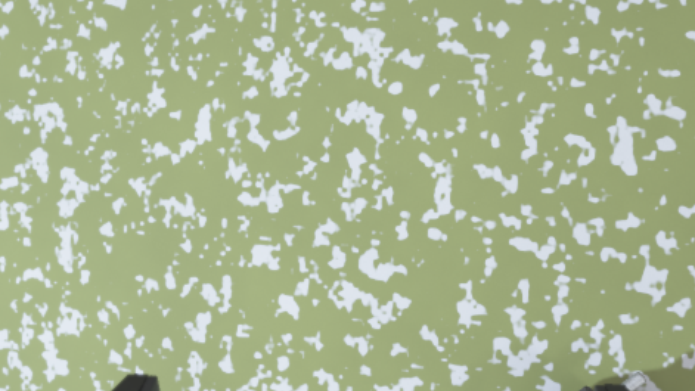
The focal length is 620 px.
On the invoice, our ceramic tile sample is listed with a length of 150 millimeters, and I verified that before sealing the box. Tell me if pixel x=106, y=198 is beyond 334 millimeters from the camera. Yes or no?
no
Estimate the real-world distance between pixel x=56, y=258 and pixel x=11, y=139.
Taking depth into account, pixel x=56, y=258 and pixel x=11, y=139 are 61 millimeters apart.
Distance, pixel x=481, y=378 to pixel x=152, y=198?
A string stretched from pixel x=481, y=378 to pixel x=152, y=198 would measure 161 millimeters.
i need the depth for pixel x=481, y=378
In camera coordinates, pixel x=481, y=378 has a depth of 243 millimeters.
